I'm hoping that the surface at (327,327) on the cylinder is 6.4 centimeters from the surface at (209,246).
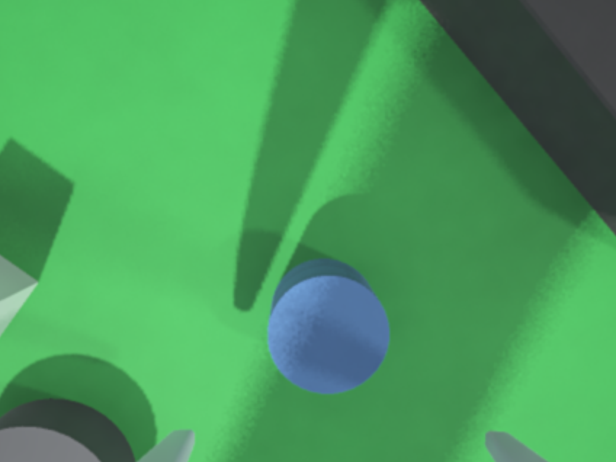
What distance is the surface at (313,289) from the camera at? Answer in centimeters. It's about 15.1 centimeters away.
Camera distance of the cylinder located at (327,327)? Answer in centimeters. It's 15.3 centimeters away.
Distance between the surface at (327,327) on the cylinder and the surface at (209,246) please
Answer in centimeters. ~5.1 centimeters
